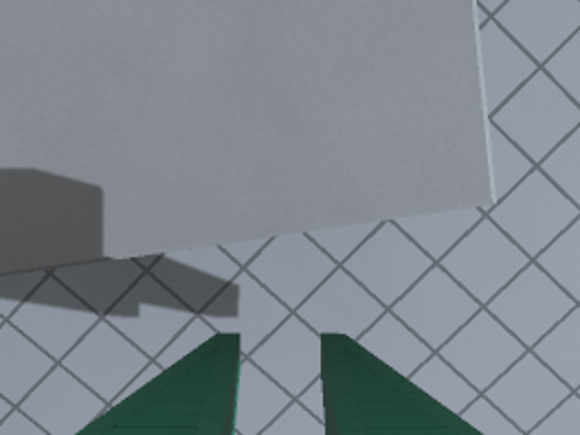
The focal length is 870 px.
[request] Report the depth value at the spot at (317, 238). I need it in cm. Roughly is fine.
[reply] Around 15cm.
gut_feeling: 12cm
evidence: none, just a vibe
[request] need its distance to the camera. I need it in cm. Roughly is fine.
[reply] Around 15cm.
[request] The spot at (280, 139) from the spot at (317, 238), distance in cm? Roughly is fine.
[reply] Around 4cm.
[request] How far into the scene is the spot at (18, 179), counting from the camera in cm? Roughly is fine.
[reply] Around 12cm.
